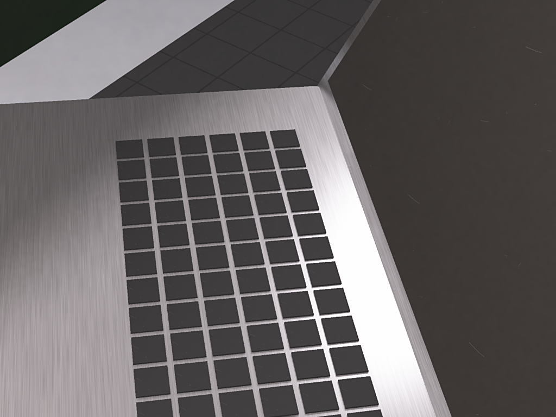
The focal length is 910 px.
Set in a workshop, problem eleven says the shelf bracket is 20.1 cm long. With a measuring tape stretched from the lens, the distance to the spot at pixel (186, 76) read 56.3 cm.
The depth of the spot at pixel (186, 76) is 56.3 cm.
